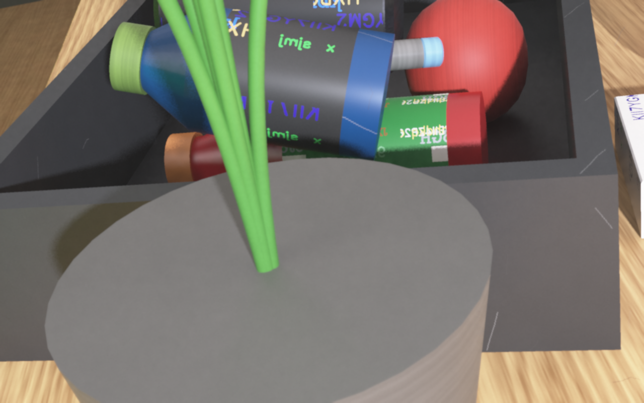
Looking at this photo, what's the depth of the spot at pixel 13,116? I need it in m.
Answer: 2.889m
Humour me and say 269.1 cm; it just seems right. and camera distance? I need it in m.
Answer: 2.889m
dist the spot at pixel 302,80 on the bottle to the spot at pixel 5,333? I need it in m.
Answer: 0.163m
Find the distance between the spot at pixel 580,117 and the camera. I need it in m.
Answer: 0.376m
